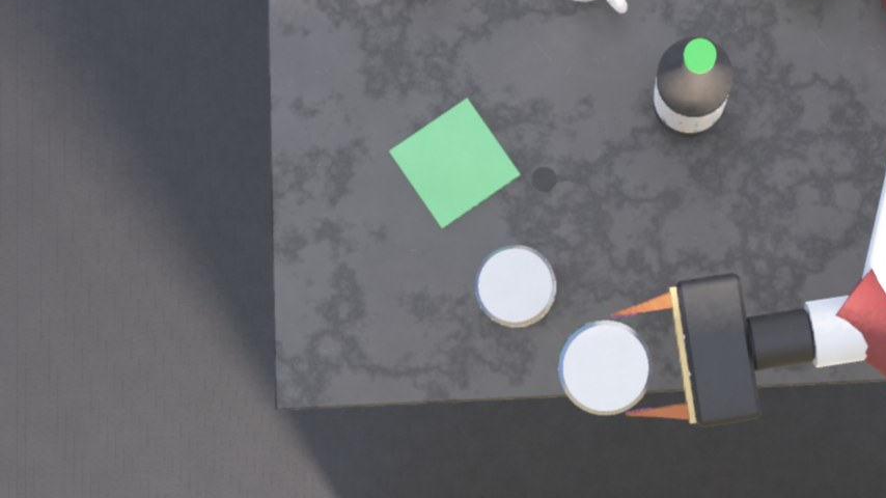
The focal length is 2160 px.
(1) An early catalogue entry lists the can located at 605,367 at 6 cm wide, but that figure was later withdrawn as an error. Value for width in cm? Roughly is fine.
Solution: 8 cm
